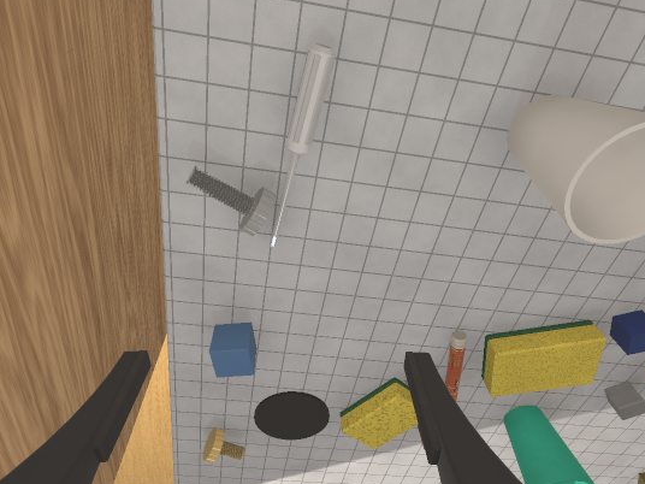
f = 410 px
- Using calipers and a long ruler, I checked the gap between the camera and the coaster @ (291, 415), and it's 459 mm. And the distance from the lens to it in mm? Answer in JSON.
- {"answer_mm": 459}
